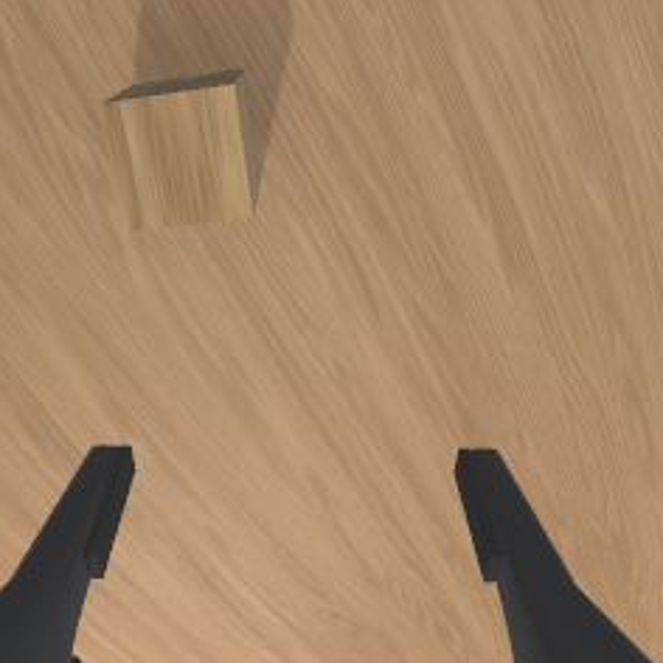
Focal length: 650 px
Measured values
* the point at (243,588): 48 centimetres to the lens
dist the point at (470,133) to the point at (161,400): 24 centimetres
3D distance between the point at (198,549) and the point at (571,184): 35 centimetres
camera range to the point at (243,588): 48 centimetres
